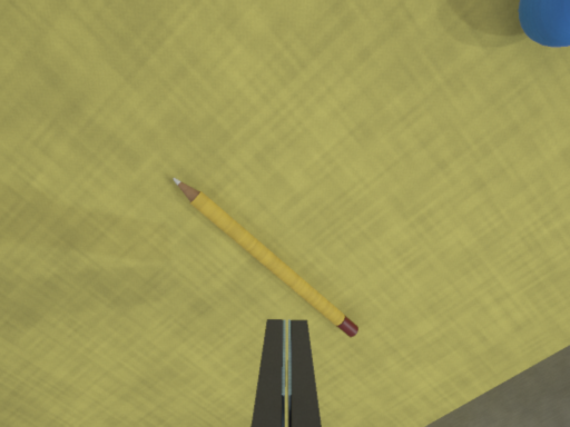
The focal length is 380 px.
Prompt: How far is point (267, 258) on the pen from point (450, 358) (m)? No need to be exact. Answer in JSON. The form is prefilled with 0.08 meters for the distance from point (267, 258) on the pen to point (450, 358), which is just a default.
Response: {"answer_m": 0.14}

